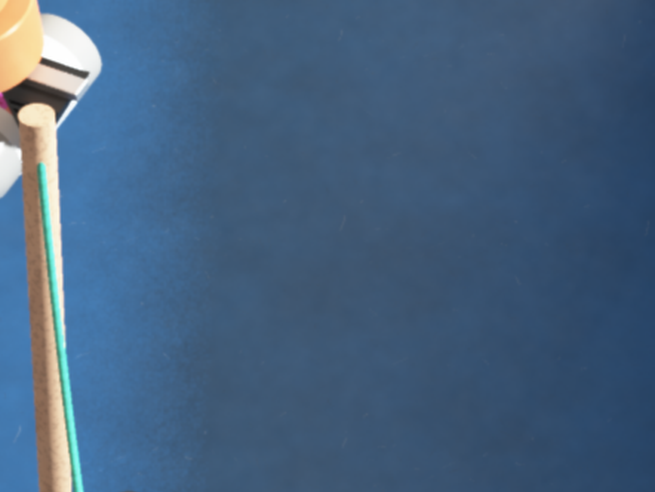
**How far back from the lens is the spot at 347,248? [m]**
1.76

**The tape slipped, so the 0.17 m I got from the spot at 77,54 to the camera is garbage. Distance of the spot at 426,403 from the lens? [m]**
1.67

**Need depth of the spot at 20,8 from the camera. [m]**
1.49

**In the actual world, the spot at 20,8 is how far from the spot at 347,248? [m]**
0.34

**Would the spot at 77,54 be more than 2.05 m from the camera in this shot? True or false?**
false

